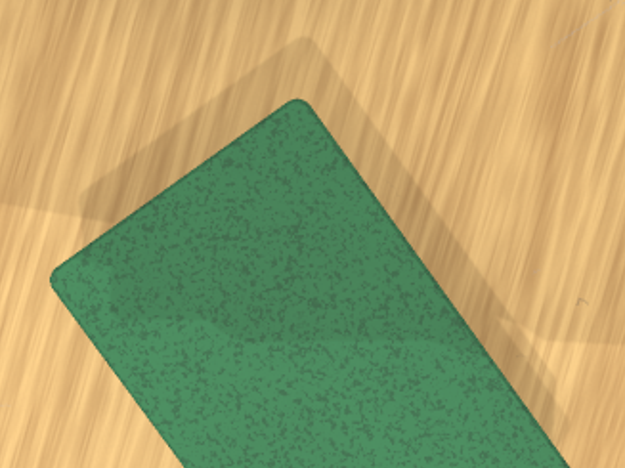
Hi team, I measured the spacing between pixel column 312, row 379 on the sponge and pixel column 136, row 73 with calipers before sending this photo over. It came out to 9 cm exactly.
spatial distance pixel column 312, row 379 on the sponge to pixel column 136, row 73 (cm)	9
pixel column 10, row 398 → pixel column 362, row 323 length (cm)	9.5
